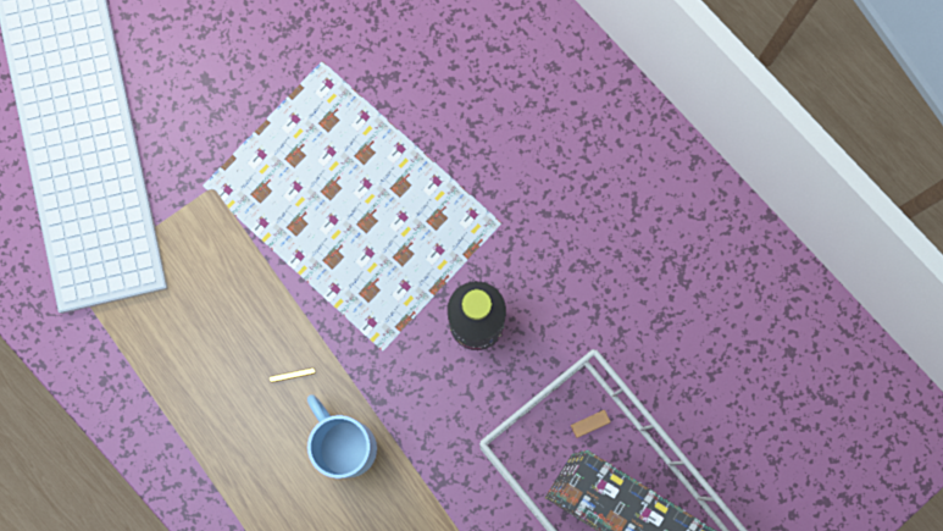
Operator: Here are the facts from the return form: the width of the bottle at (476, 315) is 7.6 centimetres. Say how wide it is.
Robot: 7.6 centimetres
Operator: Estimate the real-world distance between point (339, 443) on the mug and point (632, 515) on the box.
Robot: approx. 46.7 centimetres
